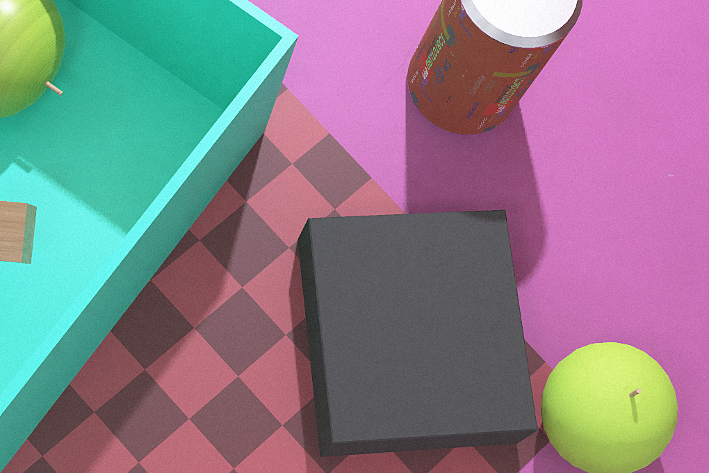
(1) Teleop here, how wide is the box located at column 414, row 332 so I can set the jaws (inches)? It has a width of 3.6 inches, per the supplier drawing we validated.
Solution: 3.6 inches
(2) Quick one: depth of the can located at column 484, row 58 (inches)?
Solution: 24.6 inches
